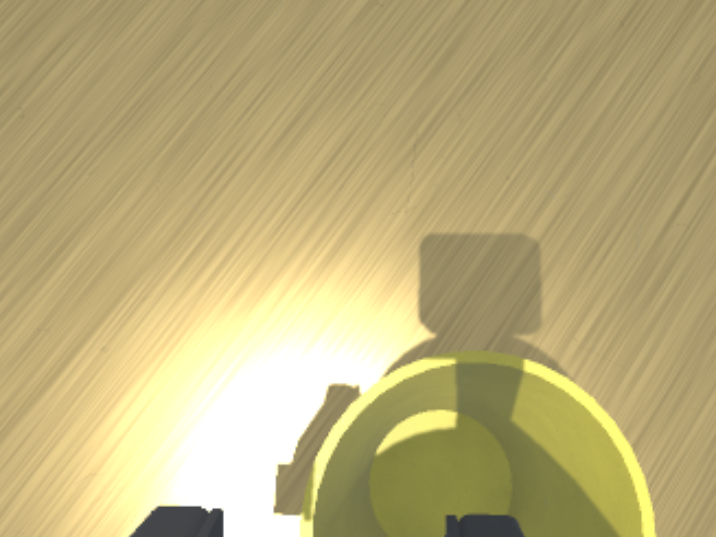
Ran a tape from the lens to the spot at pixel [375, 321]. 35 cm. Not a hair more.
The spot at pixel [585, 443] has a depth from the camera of 23.5 cm.
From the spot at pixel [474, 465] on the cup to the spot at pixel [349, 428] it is 13.2 cm.
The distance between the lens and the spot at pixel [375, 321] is 35 cm.
